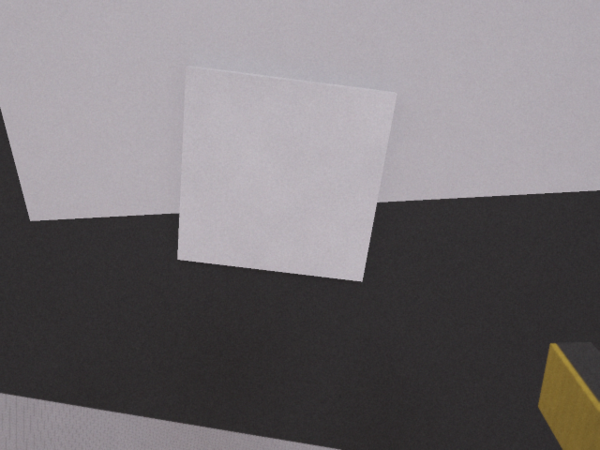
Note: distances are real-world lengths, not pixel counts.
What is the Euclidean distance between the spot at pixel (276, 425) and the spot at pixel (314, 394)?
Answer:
0.026 meters
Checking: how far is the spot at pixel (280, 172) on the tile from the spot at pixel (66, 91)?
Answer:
0.086 meters
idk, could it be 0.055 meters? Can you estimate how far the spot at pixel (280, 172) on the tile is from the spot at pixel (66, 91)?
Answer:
0.086 meters
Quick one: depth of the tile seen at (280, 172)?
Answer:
0.205 meters
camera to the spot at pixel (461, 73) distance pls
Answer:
0.196 meters
